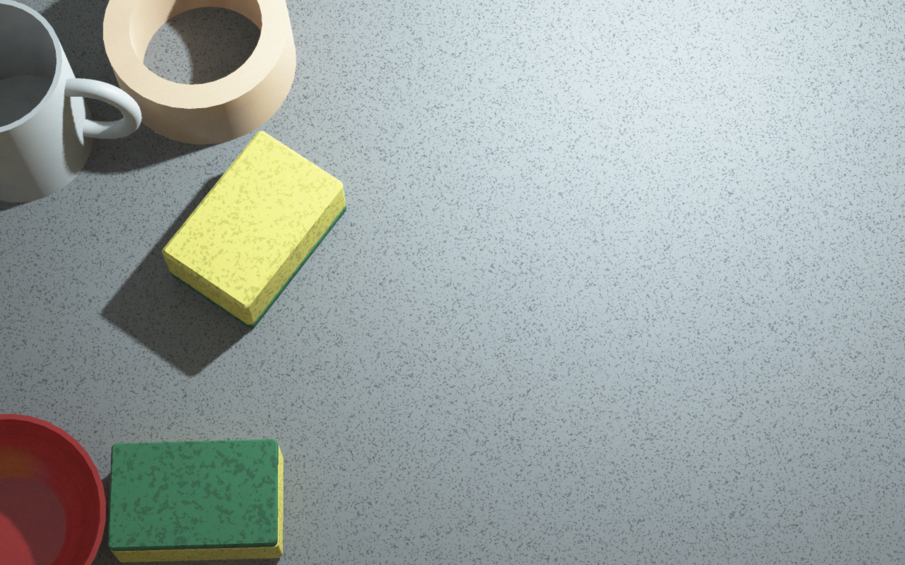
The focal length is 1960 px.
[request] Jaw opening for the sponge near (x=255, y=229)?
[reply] Close to 6.6 centimetres.
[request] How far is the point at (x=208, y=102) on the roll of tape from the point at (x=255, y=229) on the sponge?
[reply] The distance is about 7.8 centimetres.
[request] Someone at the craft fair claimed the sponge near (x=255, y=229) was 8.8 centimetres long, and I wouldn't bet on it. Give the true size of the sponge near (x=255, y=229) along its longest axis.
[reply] 9.6 centimetres end to end.
